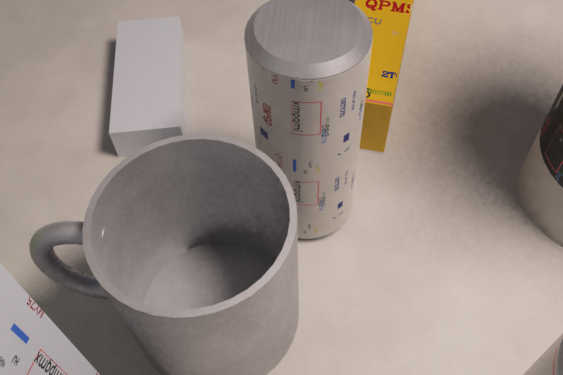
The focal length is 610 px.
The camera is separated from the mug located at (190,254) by 336 millimetres.
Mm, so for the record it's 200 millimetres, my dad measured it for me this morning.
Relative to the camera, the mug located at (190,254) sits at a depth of 200 millimetres.
